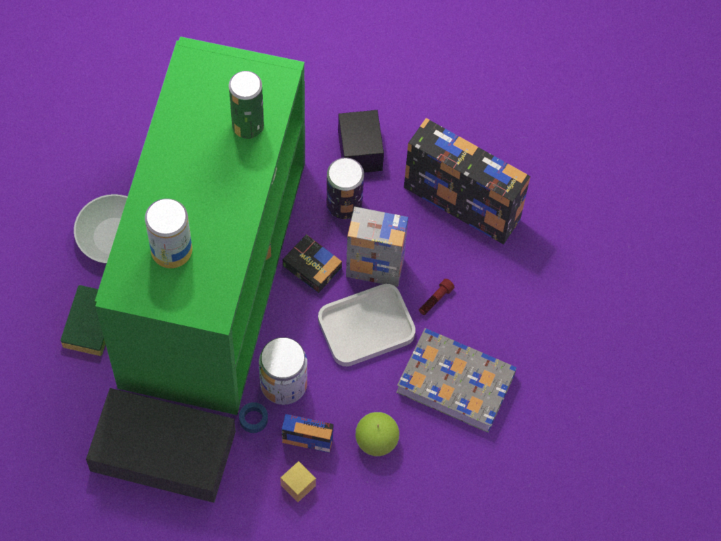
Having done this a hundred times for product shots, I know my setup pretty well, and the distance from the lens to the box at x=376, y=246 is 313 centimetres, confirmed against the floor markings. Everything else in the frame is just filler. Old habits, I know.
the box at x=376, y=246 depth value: 313 centimetres.
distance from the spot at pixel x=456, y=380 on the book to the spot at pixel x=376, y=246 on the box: 27 centimetres.
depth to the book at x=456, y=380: 315 centimetres.
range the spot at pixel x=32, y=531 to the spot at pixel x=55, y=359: 32 centimetres.
